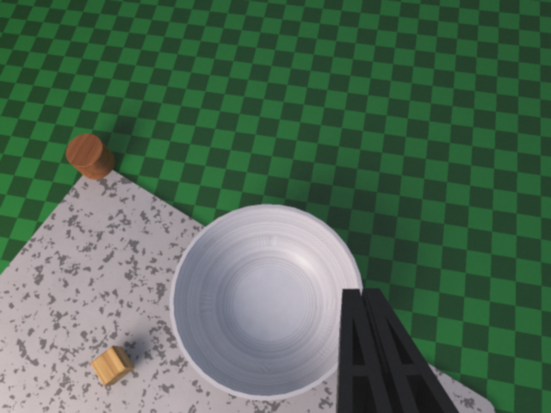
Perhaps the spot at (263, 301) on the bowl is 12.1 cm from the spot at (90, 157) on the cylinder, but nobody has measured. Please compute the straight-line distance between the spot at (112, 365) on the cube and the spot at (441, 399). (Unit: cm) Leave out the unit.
31.8
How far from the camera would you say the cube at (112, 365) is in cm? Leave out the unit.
34.9
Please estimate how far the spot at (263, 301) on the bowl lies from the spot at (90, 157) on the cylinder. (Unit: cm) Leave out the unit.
20
